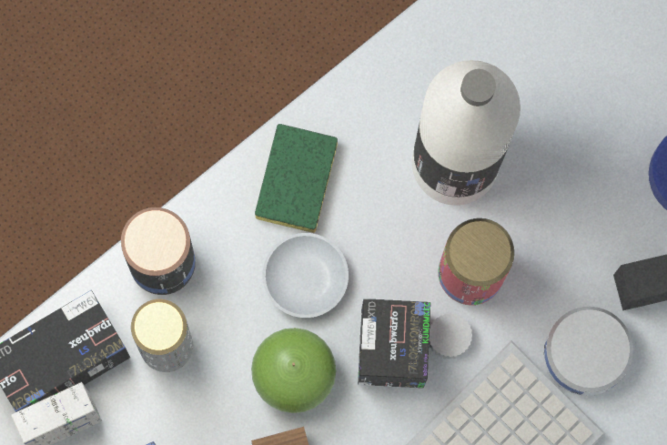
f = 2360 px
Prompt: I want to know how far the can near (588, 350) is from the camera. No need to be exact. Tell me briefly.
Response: 8 feet from the camera.

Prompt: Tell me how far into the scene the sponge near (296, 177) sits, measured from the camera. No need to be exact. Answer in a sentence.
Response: It's roughly 8 feet from the lens.

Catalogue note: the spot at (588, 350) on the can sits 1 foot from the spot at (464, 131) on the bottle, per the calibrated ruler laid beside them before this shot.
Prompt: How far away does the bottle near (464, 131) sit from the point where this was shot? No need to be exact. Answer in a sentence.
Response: The camera is 7 feet from the bottle near (464, 131).

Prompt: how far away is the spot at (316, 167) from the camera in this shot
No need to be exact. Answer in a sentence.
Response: It's 8 feet away.

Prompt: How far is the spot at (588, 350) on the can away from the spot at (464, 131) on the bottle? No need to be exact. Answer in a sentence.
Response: It's 1 foot.

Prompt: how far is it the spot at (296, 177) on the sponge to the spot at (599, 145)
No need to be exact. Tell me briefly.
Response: 1 foot

